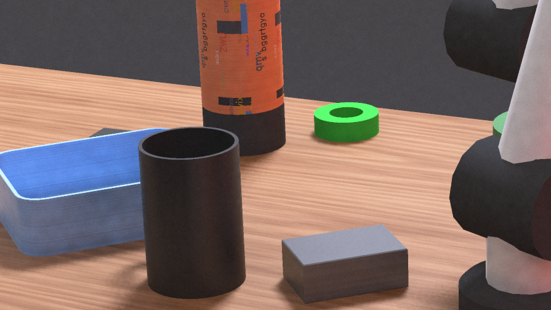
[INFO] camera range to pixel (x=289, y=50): 4.4 meters.
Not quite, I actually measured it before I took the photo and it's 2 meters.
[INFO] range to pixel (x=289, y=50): 2 meters.
